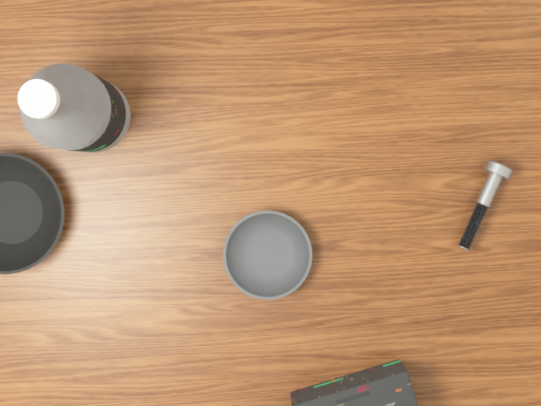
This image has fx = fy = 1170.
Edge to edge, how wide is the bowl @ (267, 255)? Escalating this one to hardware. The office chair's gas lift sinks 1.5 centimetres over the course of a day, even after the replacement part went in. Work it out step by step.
Depth ≈ 120.2 cm
Endpoints: (223, 255), (311, 255)
Apparent span = 311 − 223 = 88 px
Physical span = depth × apparent span / focal length = 120.2 × 88 / 1170 = 9.0 cm
